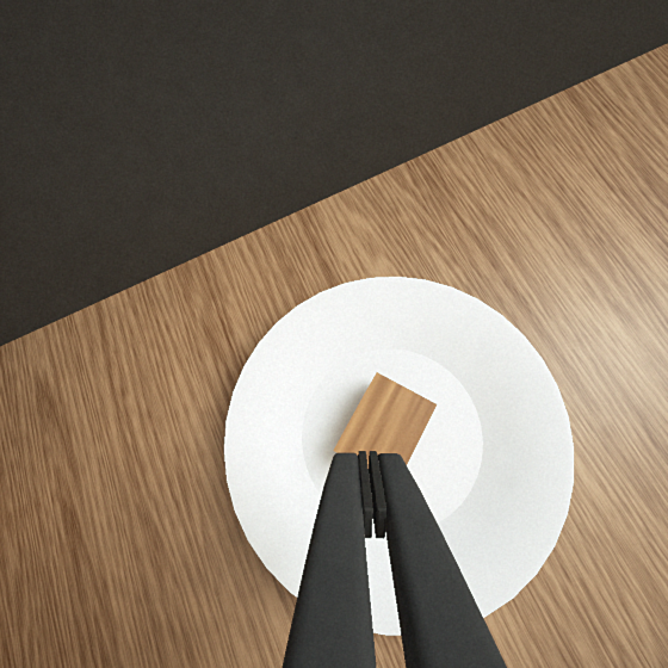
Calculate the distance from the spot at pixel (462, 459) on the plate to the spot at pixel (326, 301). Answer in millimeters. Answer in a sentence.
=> The direct distance between the spot at pixel (462, 459) on the plate and the spot at pixel (326, 301) works out to 99 mm.
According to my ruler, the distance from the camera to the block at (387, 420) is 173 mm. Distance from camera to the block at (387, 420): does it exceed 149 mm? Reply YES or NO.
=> YES
